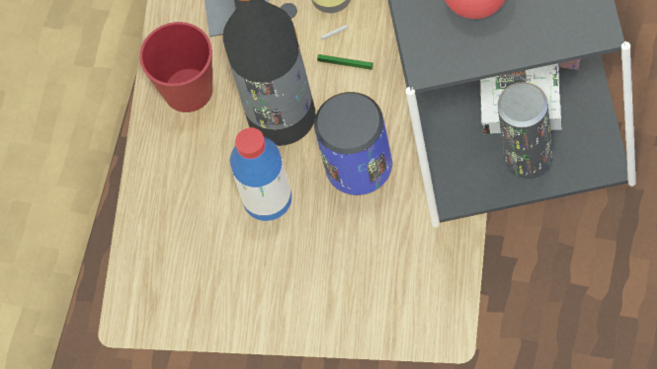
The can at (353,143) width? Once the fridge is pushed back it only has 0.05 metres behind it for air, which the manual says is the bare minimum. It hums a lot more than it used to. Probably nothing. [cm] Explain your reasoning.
Depth ≈ 304.3 cm
Endpoints: (320, 150), (386, 136)
Apparent size = √((386 - 320)² + (150 - 136)²) = 67 px
Focal length ≈ 2880 px
Real size = depth × apparent size / focal length = 304.3 × 67 / 2880 = 7.1 cm
